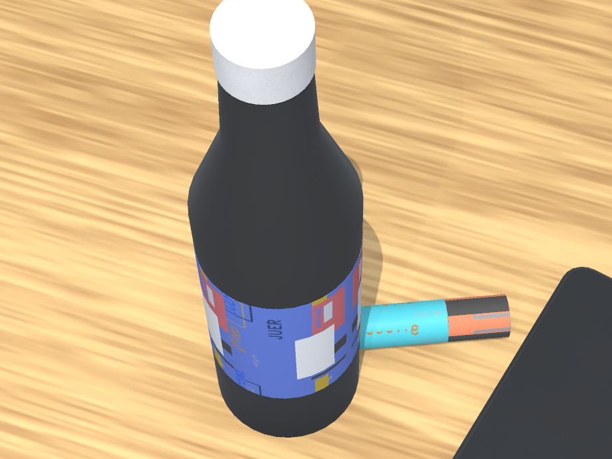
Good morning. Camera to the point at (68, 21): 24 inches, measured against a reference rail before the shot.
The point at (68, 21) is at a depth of 24 inches.
